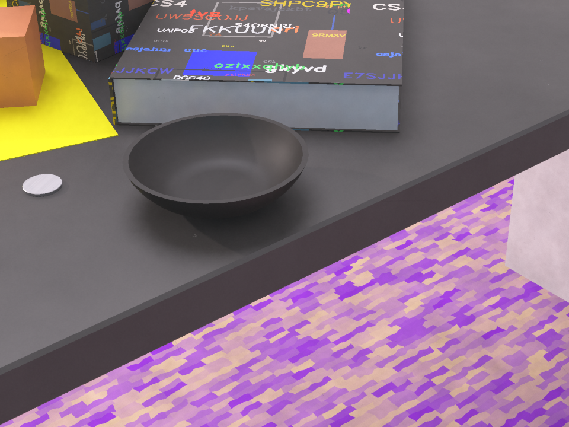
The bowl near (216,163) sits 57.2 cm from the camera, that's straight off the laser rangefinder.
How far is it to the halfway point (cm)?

28.6 cm

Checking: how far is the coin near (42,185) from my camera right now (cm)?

About 56.1 cm

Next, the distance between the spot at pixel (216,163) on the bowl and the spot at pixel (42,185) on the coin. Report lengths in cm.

About 9.4 cm

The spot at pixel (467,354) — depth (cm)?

About 150.4 cm

